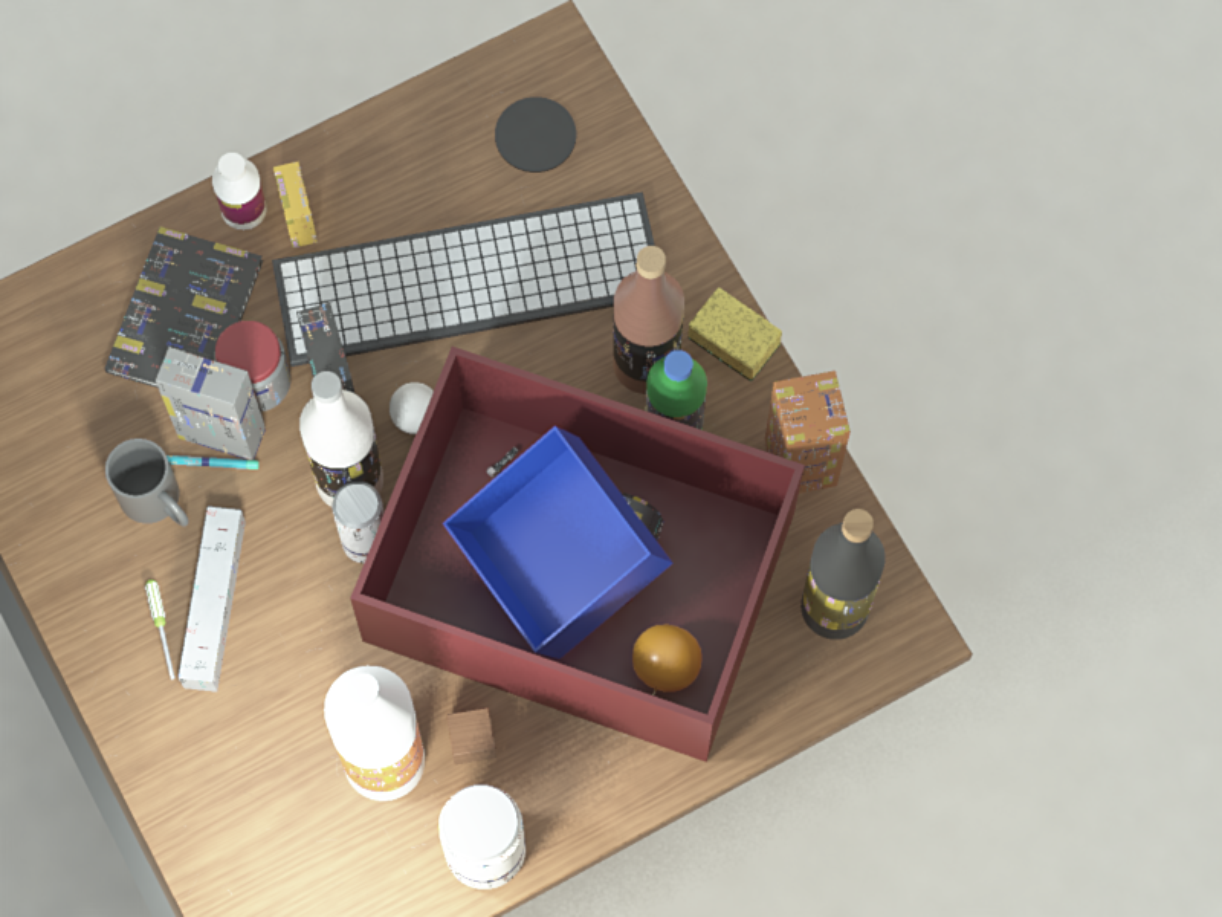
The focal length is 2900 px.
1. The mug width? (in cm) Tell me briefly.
Something like 7 cm.
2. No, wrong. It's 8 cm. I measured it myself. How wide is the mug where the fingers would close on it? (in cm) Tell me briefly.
It's 8 cm, as stated.
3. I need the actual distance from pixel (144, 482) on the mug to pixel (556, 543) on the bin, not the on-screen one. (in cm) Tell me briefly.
Straight line: 58 cm.
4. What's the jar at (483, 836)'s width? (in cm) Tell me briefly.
10 cm wide.
